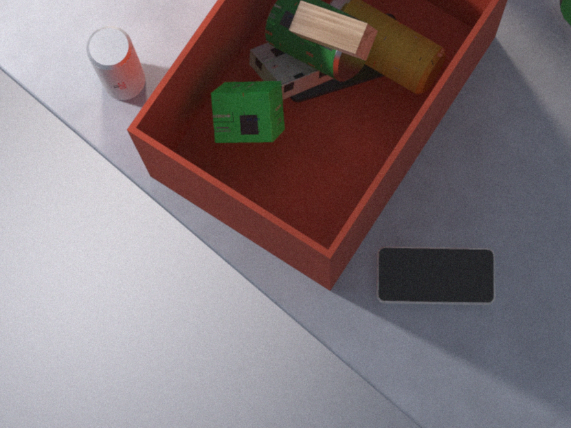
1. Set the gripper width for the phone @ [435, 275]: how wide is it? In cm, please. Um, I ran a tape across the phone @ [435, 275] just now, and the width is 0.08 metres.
8 centimetres
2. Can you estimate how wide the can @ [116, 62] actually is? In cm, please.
about 6 centimetres
